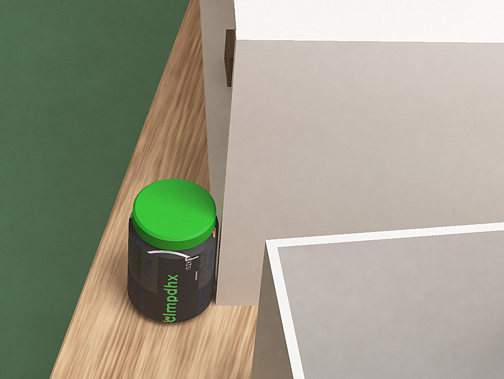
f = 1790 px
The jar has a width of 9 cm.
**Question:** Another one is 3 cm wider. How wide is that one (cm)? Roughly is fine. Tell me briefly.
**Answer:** That comes to 12 cm.

